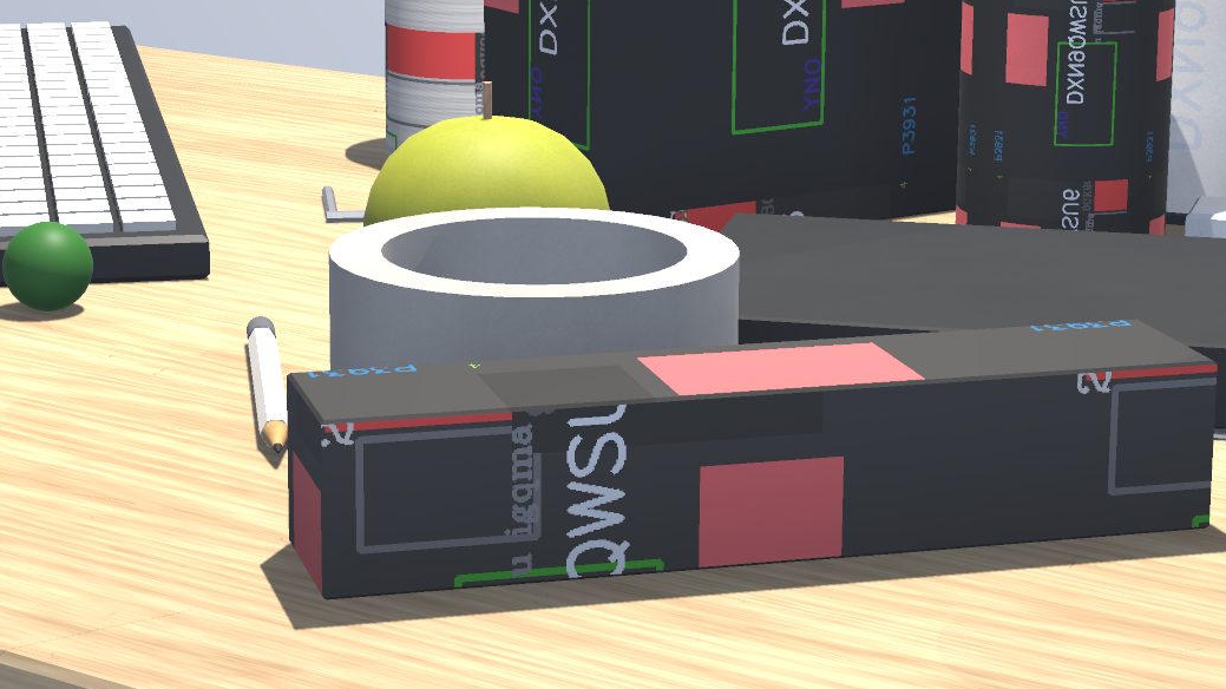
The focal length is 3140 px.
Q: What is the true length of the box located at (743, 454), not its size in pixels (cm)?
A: 20.9 centimetres.
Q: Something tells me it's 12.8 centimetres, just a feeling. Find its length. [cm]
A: 20.9 centimetres.
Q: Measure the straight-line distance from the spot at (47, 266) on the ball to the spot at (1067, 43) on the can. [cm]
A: 31.5 centimetres.
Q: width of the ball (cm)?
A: 2.6 centimetres.
